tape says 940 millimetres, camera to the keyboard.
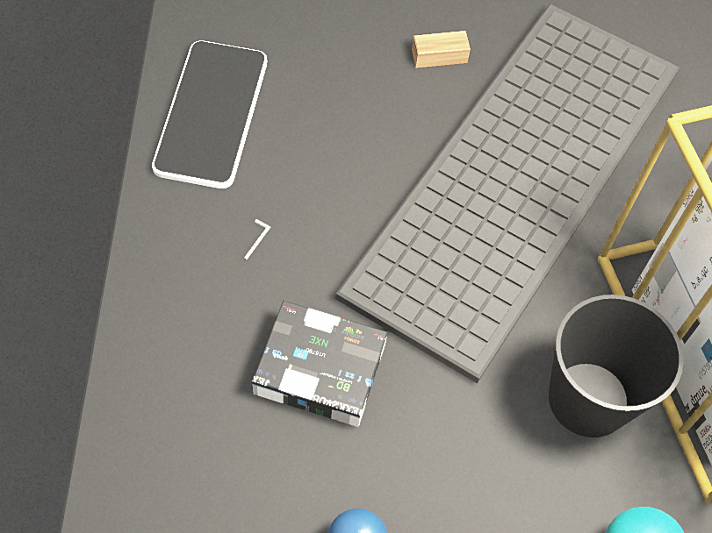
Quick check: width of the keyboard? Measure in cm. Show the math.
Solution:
Distance ≈ 94.0 cm (as stated)
Edge pixels: (446, 143), (577, 228)
Span in the image = √((577 − 446)² + (228 − 143)²) = 156 px
Focal length ≈ 1130 px
Real span = distance × span in the image ÷ focal length = 94.0 × 156 ÷ 1130 = 13.0 cm
